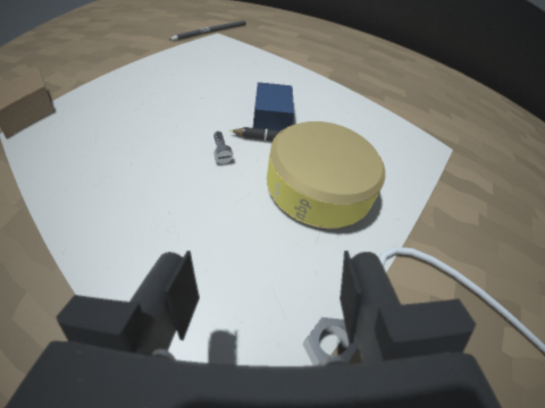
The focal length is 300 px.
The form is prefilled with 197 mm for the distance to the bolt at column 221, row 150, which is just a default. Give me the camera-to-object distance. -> 227 mm
